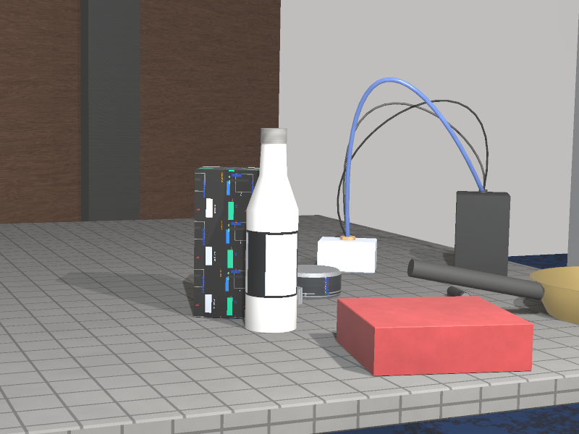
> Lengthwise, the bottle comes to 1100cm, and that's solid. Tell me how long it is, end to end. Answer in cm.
1100cm can't be right. It looks like about 23.1cm.
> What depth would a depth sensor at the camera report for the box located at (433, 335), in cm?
104.1cm.
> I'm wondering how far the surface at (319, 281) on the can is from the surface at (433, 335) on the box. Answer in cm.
40cm.
